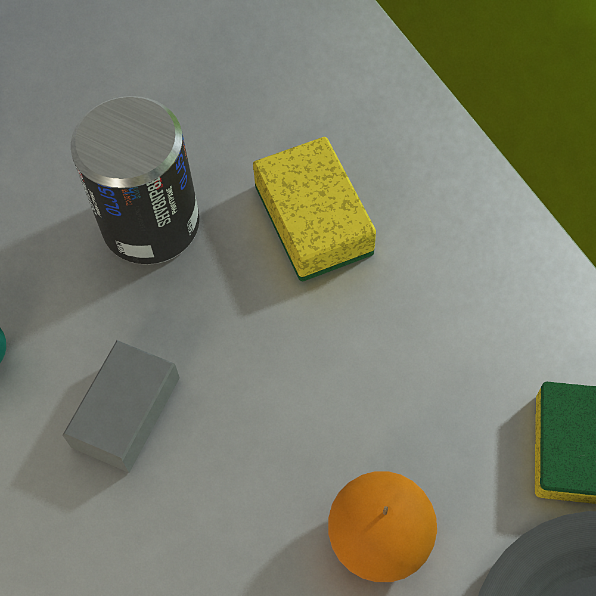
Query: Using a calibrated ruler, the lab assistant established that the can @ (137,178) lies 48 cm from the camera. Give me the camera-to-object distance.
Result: 48 cm
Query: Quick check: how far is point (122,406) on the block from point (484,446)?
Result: 18.3 cm
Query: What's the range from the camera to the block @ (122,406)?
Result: 49.2 cm
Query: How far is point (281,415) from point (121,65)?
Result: 25.4 cm
